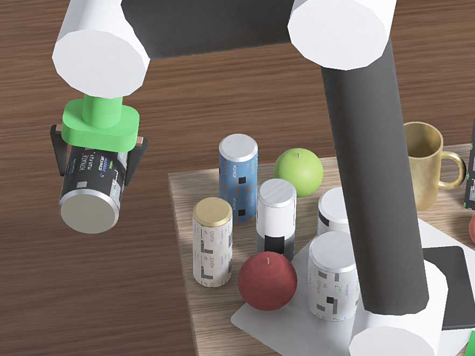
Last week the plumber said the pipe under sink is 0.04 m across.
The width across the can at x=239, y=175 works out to 0.05 m.
